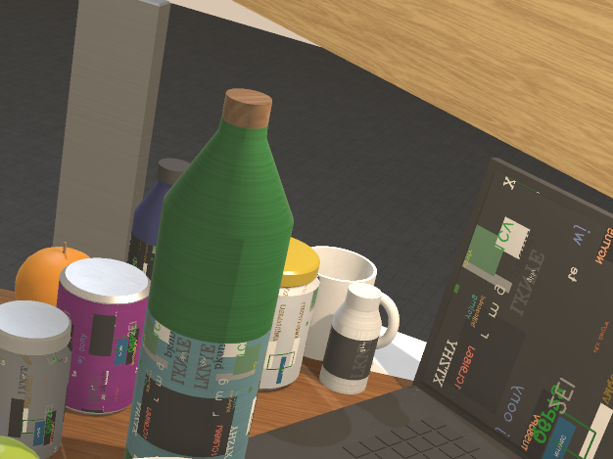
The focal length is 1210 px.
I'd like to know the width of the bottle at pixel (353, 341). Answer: The physical width of the bottle at pixel (353, 341) comes out to 4.1cm.
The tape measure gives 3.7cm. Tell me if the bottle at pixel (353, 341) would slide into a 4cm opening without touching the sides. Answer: Yes.
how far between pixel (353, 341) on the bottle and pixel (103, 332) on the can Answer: The straight-line distance between pixel (353, 341) on the bottle and pixel (103, 332) on the can is 21.2cm.
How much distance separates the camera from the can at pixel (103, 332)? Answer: The can at pixel (103, 332) sits 84.8cm from the camera.
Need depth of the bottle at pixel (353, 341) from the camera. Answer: Relative to the camera, the bottle at pixel (353, 341) sits at a depth of 95.2cm.
